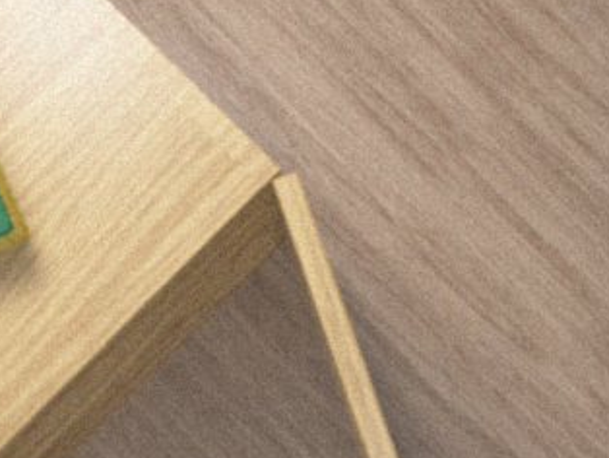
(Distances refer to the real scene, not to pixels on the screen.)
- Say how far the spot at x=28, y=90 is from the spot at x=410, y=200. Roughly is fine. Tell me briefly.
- Around 40 centimetres, point to point.
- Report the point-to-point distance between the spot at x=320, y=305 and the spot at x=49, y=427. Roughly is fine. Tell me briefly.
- Looks like 25 centimetres.
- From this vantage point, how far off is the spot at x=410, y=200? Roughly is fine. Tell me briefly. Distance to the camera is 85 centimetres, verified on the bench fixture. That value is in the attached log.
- Depth: 85 centimetres.
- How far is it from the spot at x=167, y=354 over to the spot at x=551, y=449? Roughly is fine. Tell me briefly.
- It comes to 31 centimetres.
